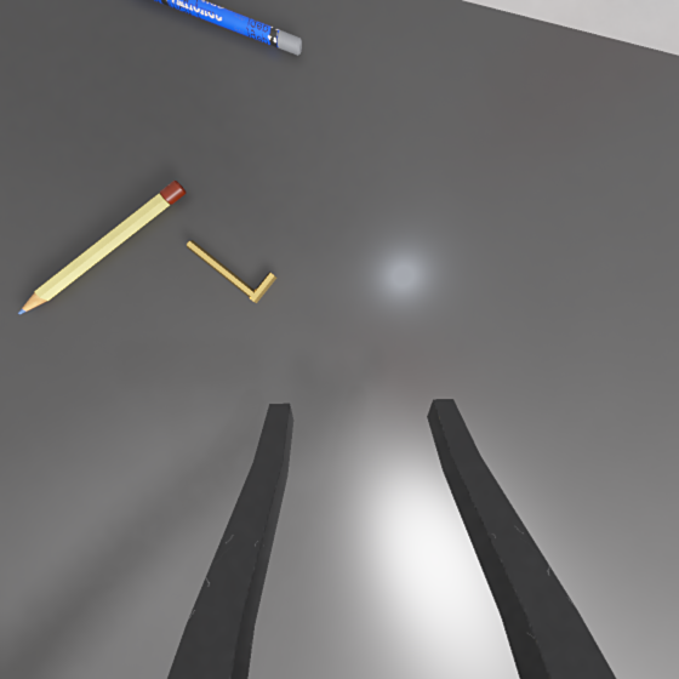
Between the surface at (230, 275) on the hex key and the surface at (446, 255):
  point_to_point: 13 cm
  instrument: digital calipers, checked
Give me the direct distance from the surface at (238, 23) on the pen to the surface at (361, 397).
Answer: approx. 21.6 cm
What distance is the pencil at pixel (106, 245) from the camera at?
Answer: approx. 15.5 cm
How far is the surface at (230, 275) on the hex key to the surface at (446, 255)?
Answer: 13 cm
